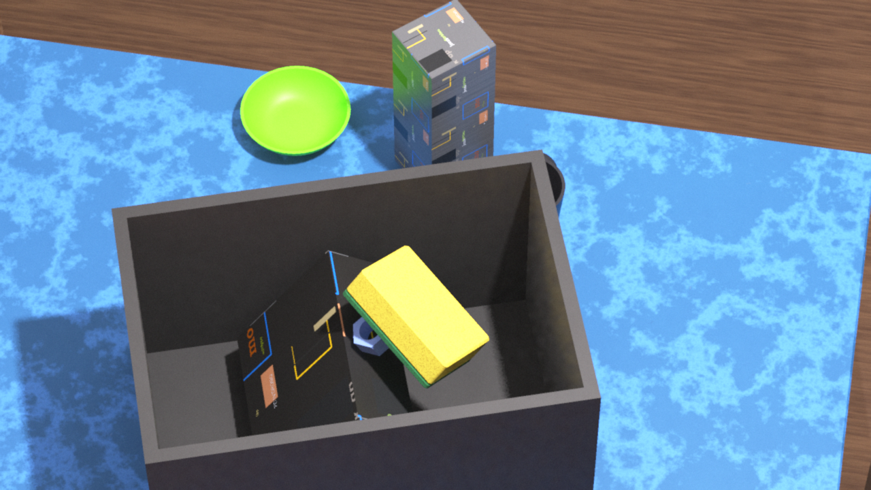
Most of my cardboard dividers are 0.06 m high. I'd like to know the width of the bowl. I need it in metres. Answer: 0.11
